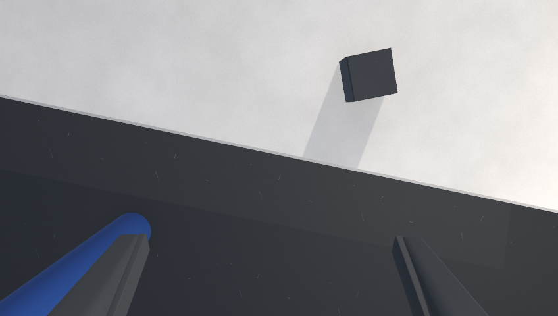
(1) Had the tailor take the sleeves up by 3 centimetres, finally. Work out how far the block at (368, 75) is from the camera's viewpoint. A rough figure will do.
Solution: 21 centimetres
